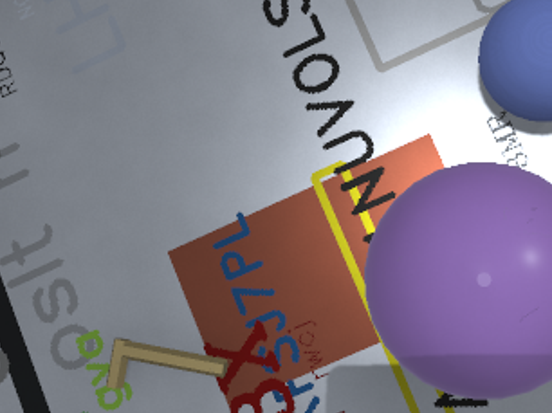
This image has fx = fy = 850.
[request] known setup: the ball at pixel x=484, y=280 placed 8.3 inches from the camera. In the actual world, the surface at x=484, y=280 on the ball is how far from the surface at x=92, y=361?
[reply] I get 6 inches.
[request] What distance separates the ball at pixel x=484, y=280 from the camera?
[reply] Depth: 8.3 inches.
